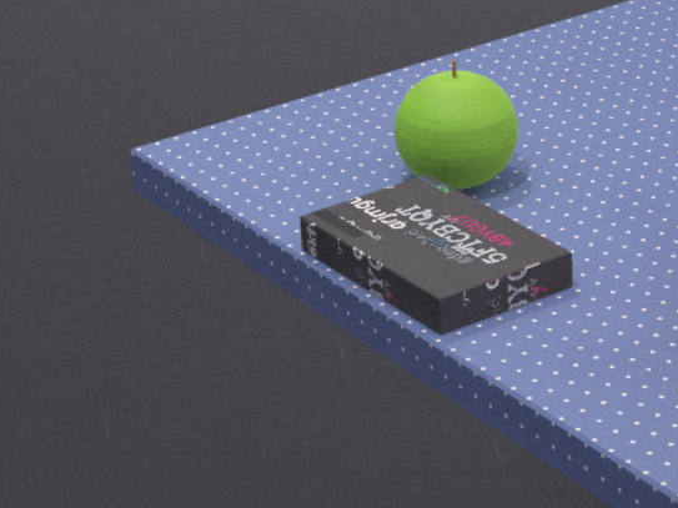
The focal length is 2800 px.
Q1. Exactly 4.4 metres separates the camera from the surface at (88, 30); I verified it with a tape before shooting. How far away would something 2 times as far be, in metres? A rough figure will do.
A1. 8.8 metres

